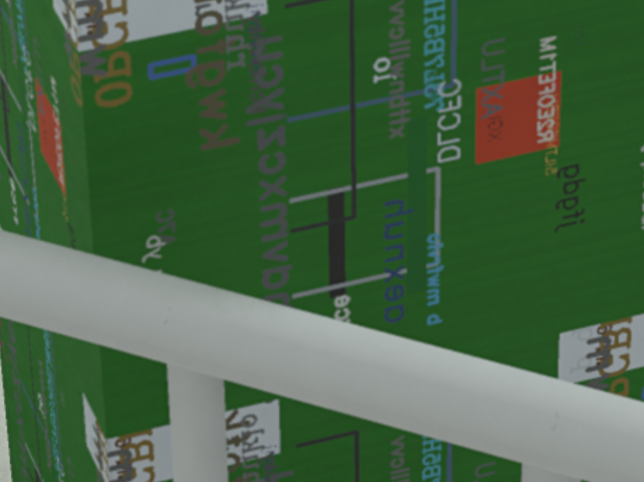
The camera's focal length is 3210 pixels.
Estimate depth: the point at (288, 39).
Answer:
40.9 centimeters
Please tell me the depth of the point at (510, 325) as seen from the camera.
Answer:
44.9 centimeters
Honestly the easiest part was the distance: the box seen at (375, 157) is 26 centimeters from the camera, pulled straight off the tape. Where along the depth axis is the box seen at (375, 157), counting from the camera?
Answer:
26 centimeters
